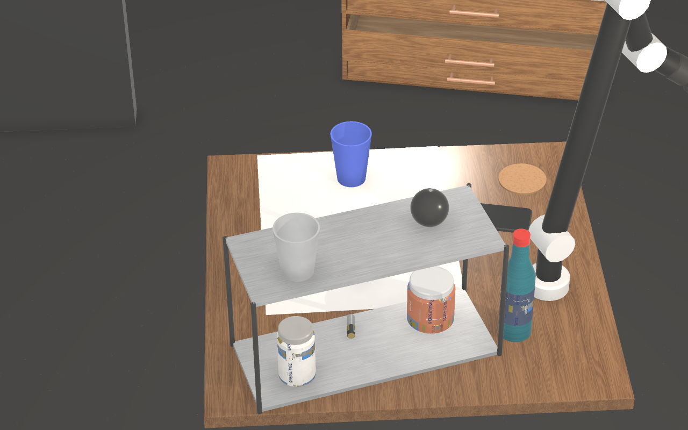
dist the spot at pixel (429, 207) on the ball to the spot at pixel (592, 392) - 0.4 meters
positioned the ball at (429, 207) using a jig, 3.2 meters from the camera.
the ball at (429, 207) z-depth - 3.2 meters
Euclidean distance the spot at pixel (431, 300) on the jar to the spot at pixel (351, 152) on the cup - 0.5 meters
